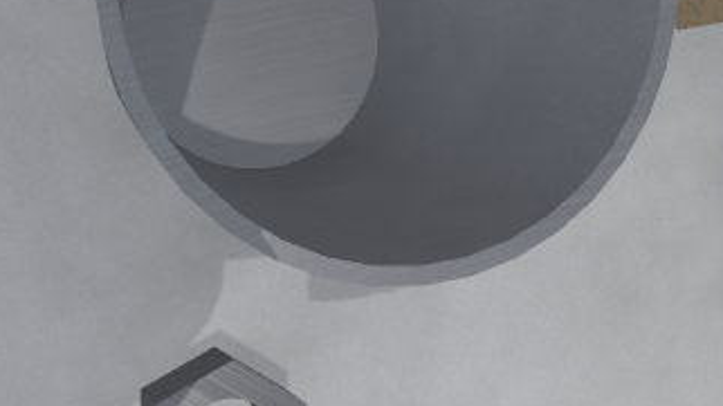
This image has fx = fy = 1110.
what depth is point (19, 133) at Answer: It's 22.4 cm away.
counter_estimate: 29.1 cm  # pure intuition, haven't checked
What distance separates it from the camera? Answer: I'd say 22.4 cm.
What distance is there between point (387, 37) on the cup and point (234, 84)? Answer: Around 3.5 cm.
